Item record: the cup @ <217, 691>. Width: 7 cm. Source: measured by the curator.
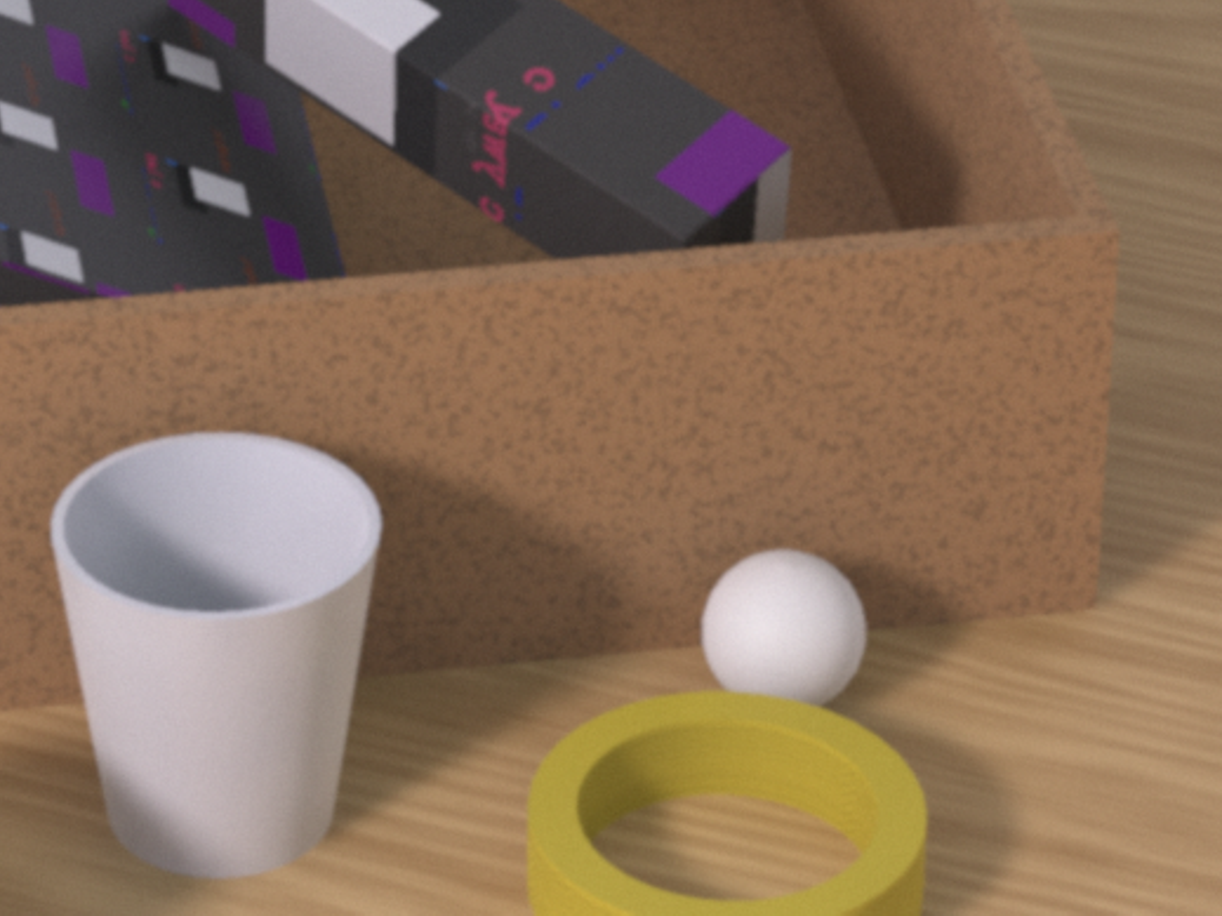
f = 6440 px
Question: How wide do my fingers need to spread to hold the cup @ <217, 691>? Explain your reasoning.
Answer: True size ≈ 7.0 cm, as given
No estimate is needed, so the answer is 7.0 cm.
